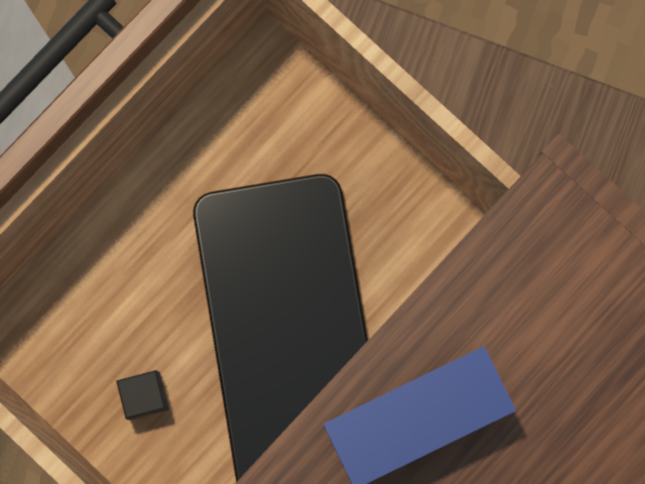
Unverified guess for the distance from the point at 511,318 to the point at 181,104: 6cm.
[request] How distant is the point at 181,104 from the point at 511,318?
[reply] about 23cm
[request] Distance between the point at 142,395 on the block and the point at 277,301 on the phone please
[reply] about 8cm
